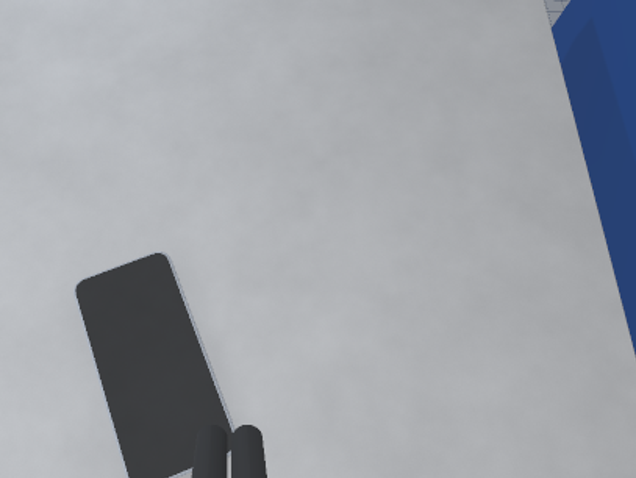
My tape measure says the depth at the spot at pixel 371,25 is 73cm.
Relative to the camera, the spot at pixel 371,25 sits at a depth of 73cm.
